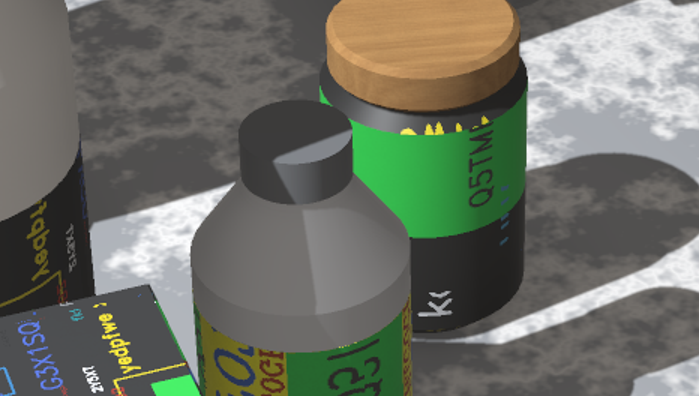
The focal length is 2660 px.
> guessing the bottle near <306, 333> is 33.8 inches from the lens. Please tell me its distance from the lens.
That's 27.5 inches.
